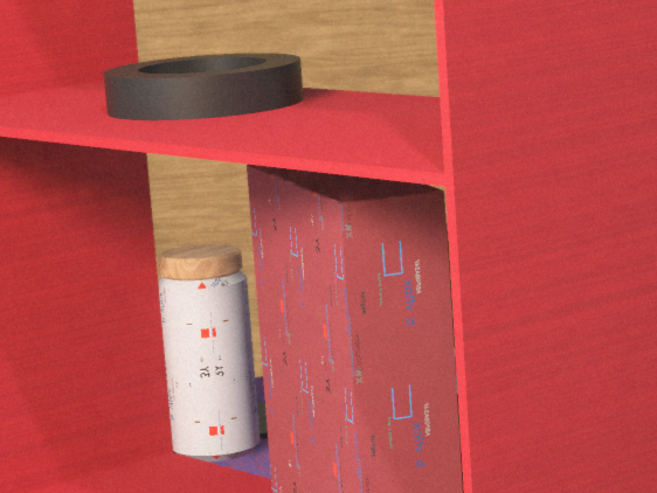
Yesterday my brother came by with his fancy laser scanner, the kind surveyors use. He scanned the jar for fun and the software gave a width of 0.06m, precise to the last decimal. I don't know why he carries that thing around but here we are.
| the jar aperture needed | 0.06m |
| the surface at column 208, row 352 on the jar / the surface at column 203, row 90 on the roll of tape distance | 0.32m |
